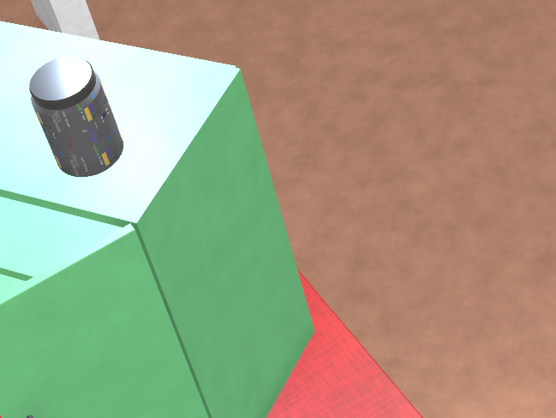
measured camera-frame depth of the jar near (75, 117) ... 1.8 meters
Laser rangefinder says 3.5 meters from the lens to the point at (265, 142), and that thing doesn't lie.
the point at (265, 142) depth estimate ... 3.5 meters
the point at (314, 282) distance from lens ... 3.2 meters
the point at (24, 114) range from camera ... 2 meters
